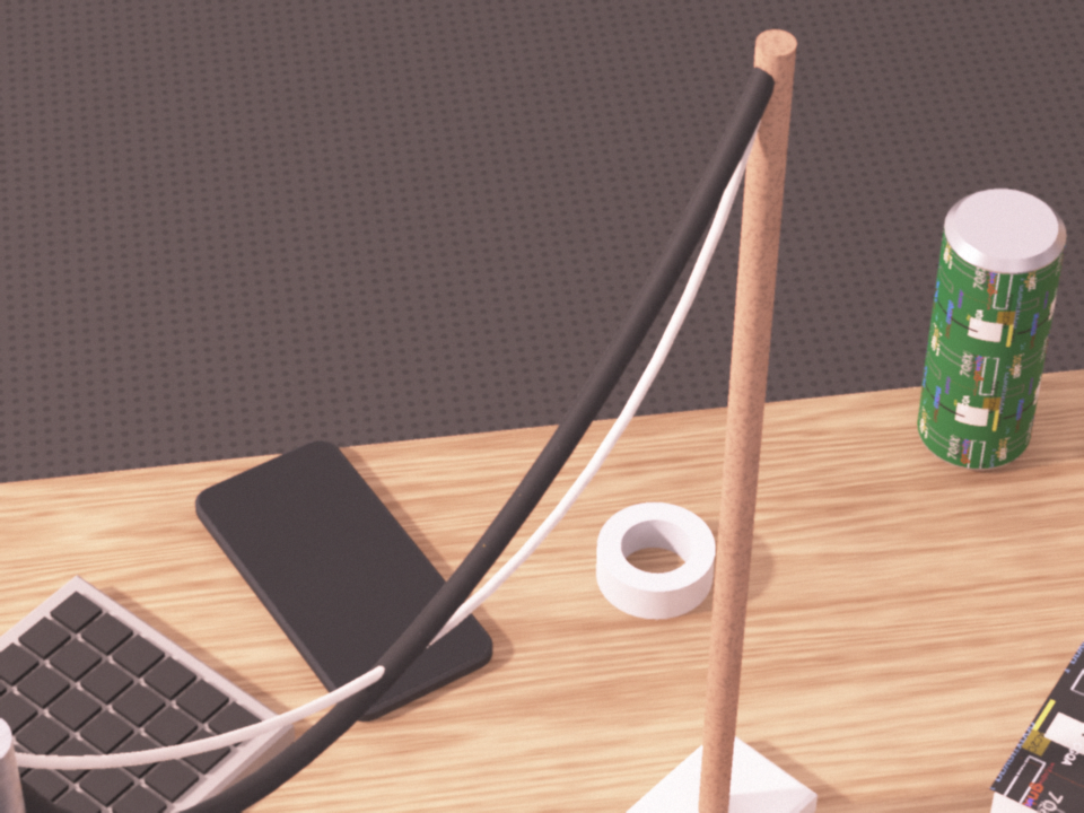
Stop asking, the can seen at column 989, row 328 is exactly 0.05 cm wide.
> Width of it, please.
That 0.05 cm doesn't fit this picture. I'd estimate 0.05 m.
